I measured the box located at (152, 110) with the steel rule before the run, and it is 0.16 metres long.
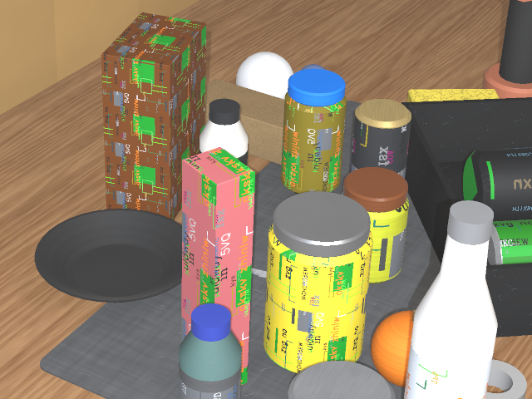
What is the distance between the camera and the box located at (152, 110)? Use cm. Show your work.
True size = 16.0 cm (as stated)
Edges: (151, 211), (154, 14)
Apparent size = √((154 − 151)² + (211 − 14)²) = 197 px
Focal length ≈ 1280 px
Distance = focal length × true size ÷ apparent size = 1280 × 16.0 ÷ 197 = 104.0 cm
